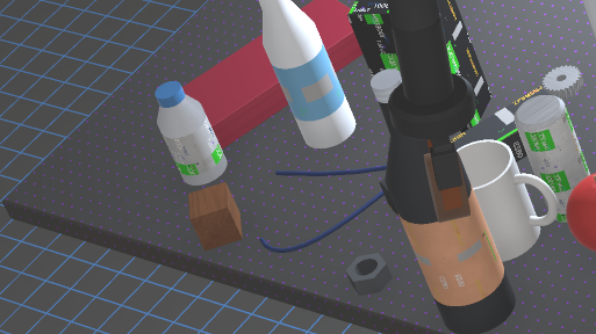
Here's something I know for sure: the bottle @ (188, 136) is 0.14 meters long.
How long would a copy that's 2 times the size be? That comes to 0.28 meters.
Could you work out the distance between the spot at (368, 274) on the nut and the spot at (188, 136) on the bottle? 0.36 meters
